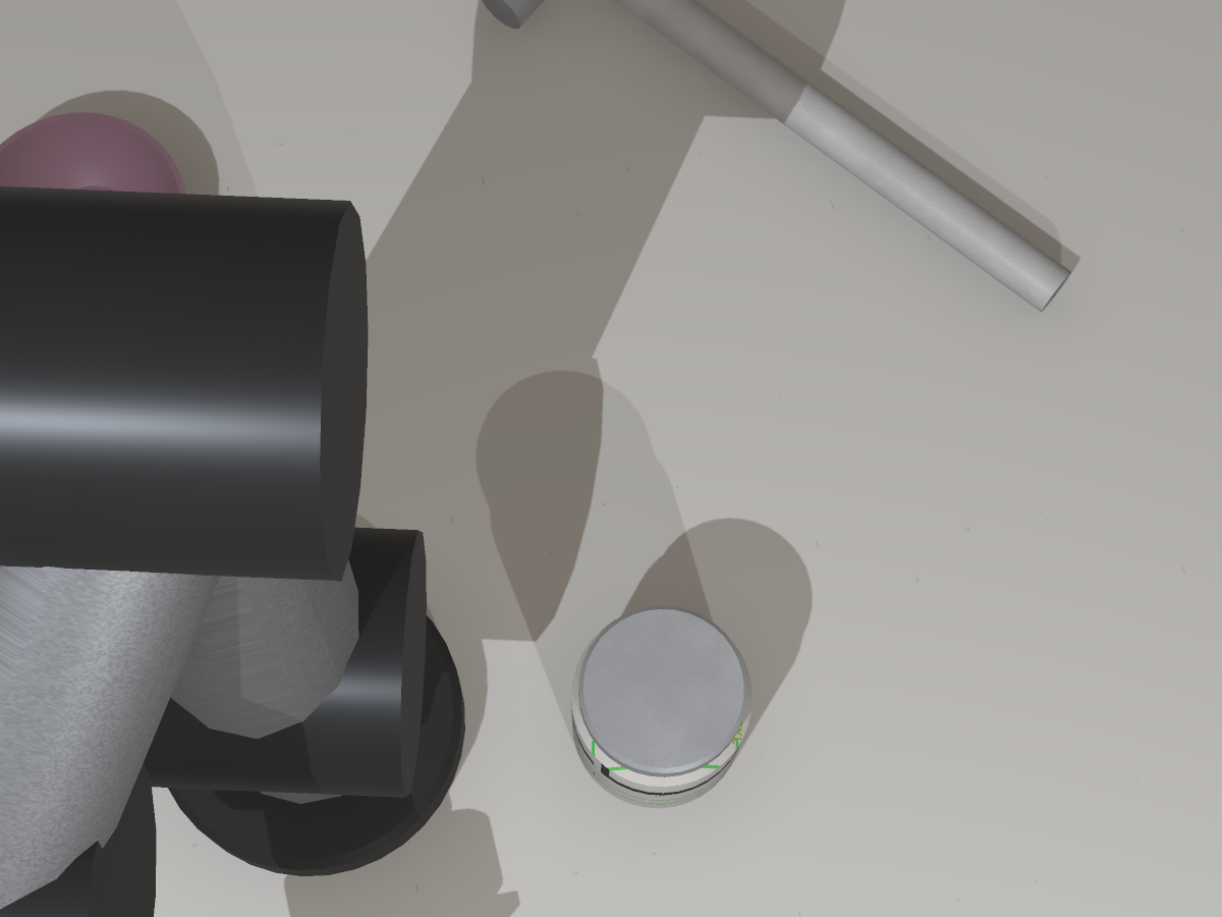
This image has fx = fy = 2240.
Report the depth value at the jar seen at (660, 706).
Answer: 0.972 m
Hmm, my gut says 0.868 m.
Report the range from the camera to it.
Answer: 0.972 m
